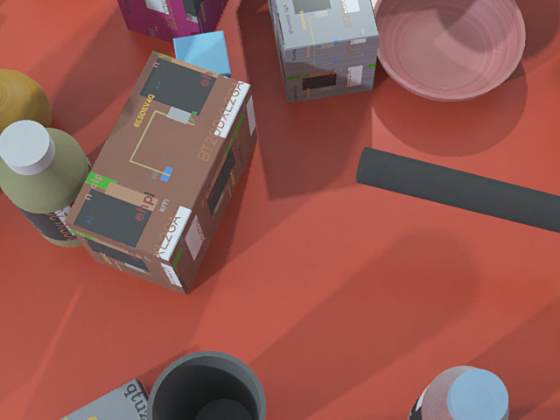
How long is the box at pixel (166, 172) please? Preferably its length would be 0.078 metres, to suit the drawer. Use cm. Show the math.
Depth ≈ 57.6 cm
Edges: (120, 270), (209, 71)
Size in pixels = √((209 - 120)² + (270 - 71)²) = 218 px
Focal length ≈ 870 px
True size = depth · size in pixels / focal length = 57.6 · 218 / 870 = 14.4 cm
